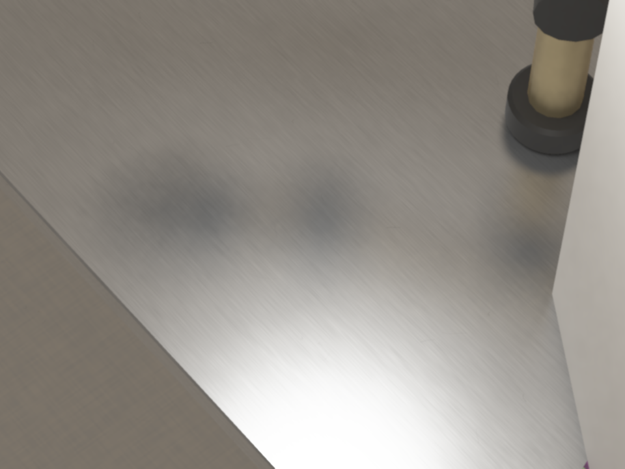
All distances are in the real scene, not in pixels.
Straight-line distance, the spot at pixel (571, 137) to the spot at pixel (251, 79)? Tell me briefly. Approximately 0.3 m.
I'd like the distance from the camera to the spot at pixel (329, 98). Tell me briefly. 2.18 m, roughly.
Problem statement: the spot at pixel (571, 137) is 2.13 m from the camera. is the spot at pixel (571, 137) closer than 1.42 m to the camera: no
